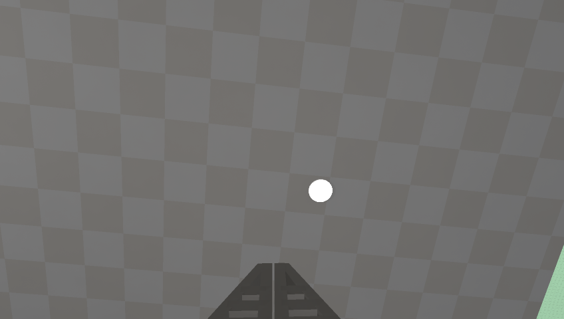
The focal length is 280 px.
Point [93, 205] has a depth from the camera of 0.28 m.
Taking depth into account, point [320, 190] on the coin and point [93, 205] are 0.227 m apart.
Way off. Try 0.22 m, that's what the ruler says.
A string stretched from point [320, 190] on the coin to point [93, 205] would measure 0.22 m.
